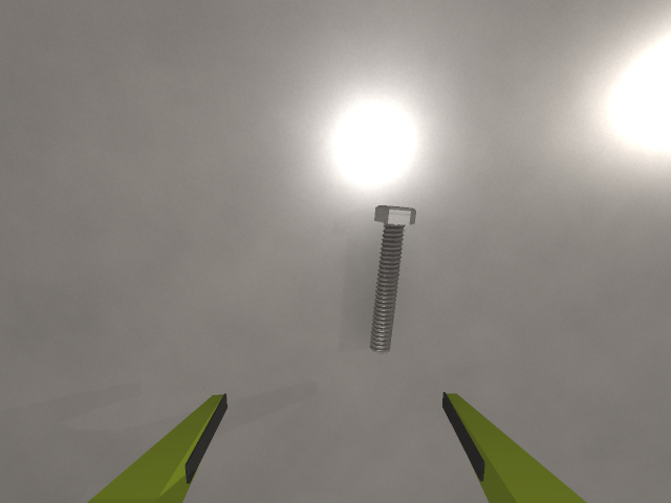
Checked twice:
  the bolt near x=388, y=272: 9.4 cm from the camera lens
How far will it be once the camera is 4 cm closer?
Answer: It works out to 5.4 cm.
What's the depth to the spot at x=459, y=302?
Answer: The depth is 10.5 cm.
